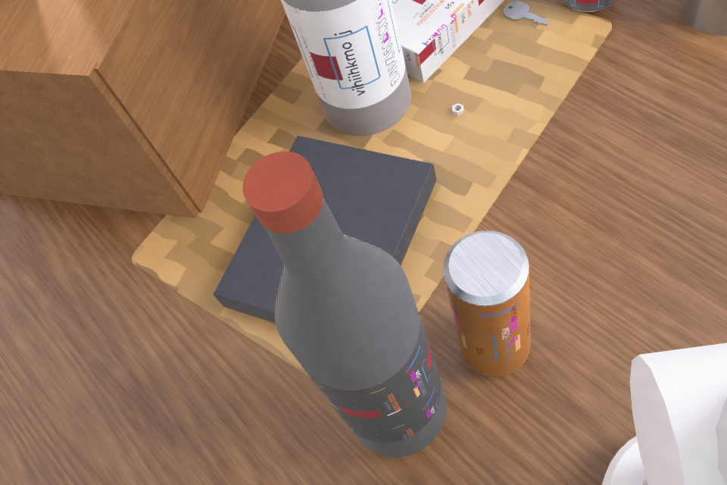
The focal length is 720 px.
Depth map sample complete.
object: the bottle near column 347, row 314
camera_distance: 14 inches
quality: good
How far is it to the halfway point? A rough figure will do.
7 inches
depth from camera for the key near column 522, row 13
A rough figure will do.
29 inches
